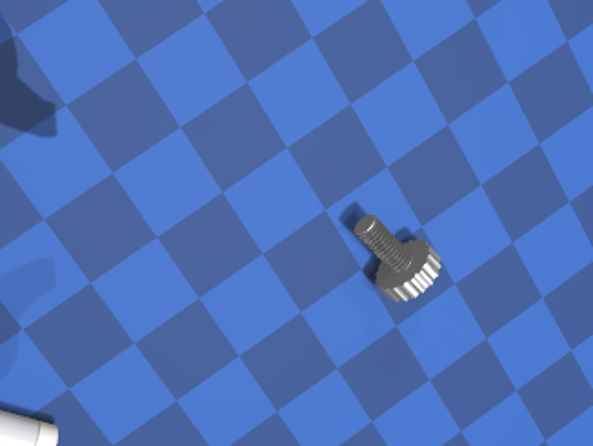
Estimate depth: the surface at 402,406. 39.7 cm
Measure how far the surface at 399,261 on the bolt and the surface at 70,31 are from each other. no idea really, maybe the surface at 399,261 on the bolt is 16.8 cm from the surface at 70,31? 17 cm
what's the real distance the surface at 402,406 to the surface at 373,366 2.7 cm
